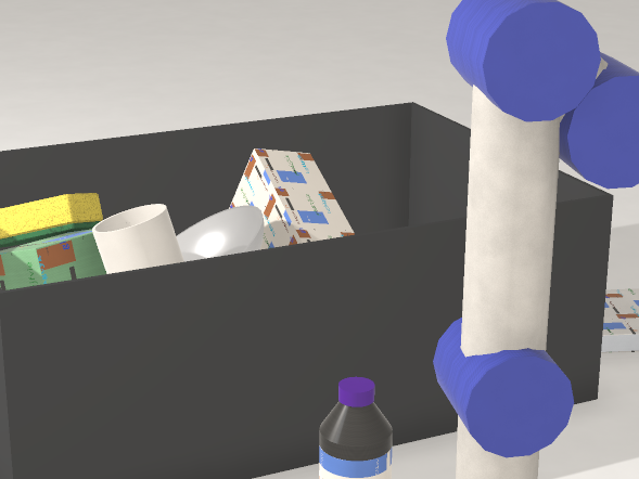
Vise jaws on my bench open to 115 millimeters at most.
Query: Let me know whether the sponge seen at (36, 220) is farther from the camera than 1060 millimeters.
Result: yes
